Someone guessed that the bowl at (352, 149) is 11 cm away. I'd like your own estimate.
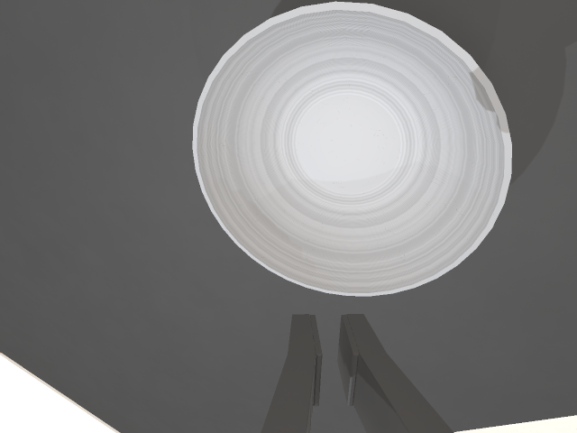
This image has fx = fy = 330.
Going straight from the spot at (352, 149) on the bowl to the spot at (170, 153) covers 16.1 cm.
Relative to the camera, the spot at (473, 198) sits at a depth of 18.8 cm.
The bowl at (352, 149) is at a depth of 23.6 cm.
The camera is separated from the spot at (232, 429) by 59.6 cm.
